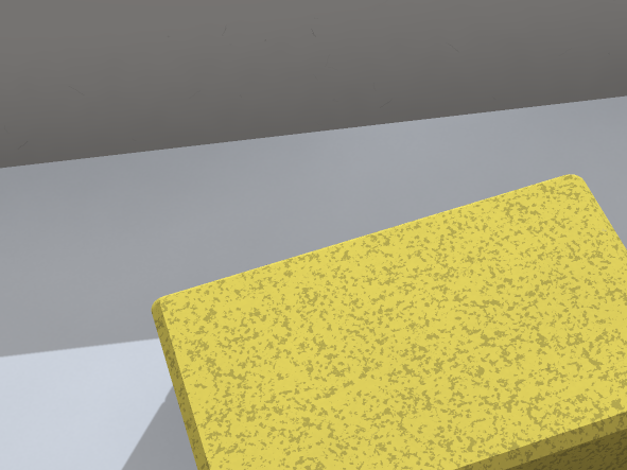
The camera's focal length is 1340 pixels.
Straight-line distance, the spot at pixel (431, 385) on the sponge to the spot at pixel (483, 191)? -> 7.6 cm.
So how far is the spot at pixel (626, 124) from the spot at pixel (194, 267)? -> 10.5 cm.
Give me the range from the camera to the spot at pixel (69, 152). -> 31.7 cm.
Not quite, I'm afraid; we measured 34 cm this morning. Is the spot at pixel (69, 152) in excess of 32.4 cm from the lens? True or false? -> True.
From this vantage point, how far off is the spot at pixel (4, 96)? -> 32.4 cm.
